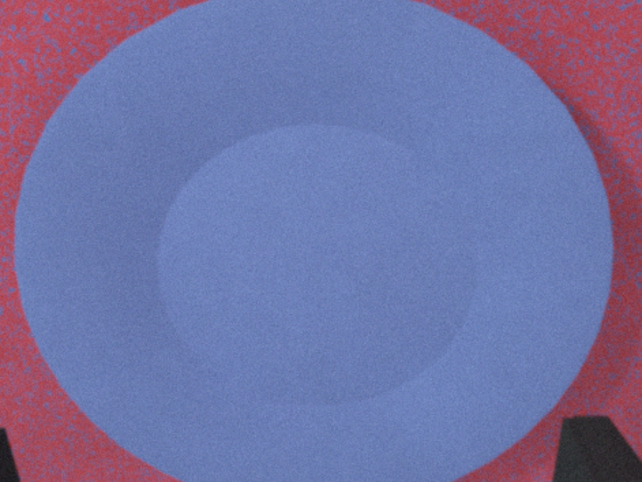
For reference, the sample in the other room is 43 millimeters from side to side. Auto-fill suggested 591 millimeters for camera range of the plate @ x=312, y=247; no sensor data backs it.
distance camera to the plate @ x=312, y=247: 246 millimeters
